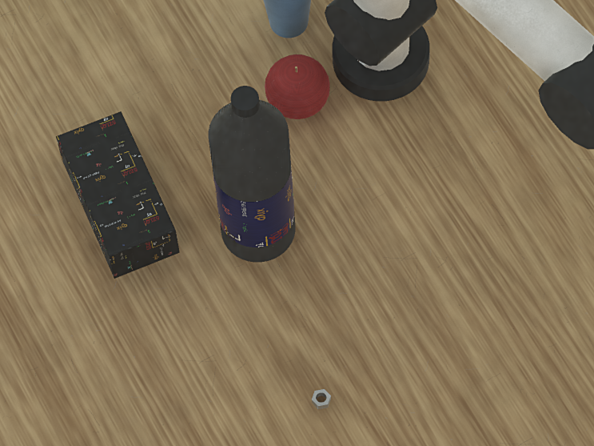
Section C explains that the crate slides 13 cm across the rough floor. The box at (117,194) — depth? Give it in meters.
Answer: The depth is 2.71 m.
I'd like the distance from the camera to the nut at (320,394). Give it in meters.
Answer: About 2.65 m.
